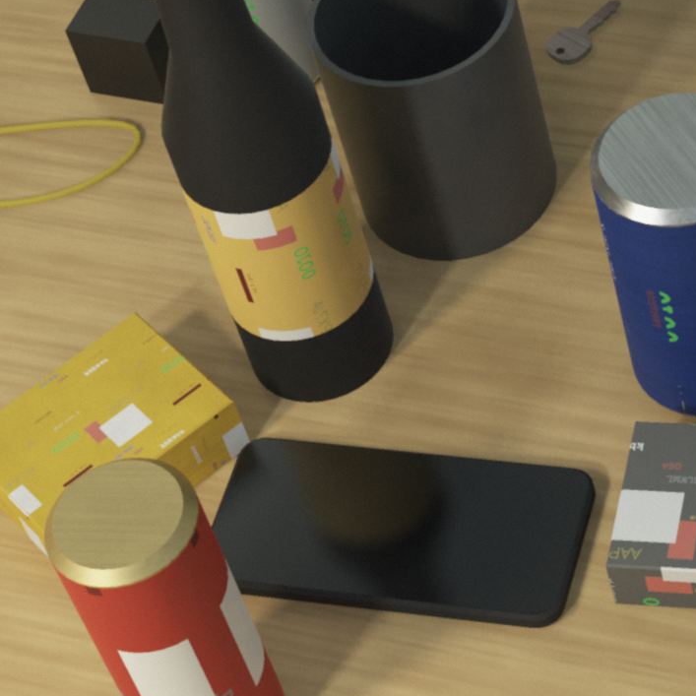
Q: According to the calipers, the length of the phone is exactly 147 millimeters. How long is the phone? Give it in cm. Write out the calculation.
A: Physical span ≈ 14.7 cm (from the question)
There's nothing to calculate: the length is 14.7 cm.
